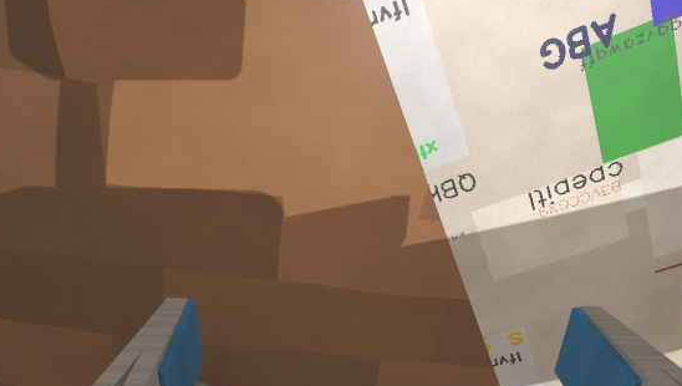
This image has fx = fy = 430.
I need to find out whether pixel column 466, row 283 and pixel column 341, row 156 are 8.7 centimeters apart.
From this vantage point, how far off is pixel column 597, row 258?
18.7 centimeters
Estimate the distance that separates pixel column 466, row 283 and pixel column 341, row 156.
7.9 centimeters
